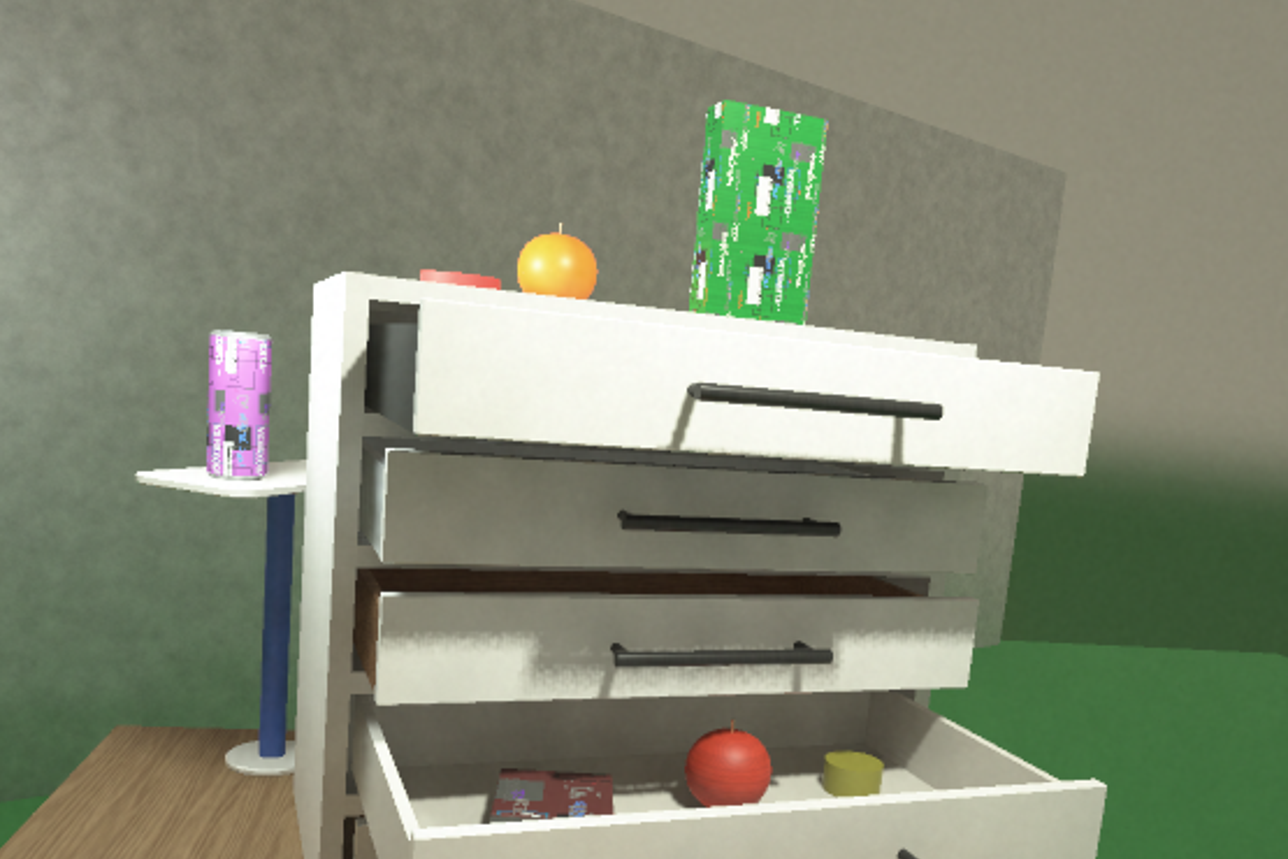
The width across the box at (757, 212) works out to 9.7cm.
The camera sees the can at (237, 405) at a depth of 99.4cm.
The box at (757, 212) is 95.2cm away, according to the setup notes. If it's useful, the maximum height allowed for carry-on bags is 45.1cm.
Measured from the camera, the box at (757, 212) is 95.2cm away.
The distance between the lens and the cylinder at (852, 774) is 94.9cm.
